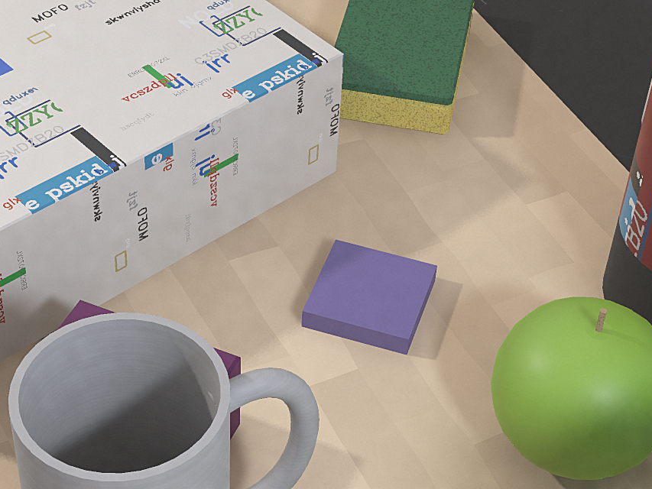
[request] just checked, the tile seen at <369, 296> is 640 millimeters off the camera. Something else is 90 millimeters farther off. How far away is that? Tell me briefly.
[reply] That would be 730 millimeters.
